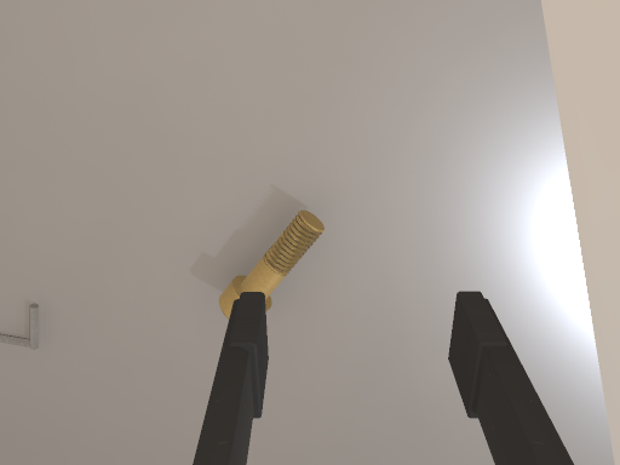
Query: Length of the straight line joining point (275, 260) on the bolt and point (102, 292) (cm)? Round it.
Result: About 10 cm.
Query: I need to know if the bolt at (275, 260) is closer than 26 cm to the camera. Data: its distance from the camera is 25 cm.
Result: Yes.
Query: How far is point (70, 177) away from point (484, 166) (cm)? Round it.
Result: Straight line: 19 cm.
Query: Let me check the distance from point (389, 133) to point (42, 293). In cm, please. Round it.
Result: 20 cm
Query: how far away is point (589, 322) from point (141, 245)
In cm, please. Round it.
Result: I get 24 cm.
